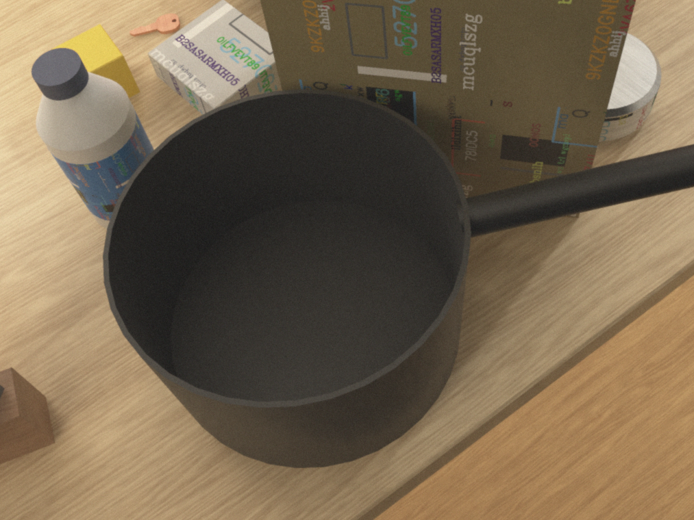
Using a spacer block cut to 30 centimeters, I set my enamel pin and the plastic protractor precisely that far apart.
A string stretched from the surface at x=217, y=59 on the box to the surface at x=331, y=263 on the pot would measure 19 centimeters.
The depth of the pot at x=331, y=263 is 57 centimeters.
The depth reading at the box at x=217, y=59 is 64 centimeters.
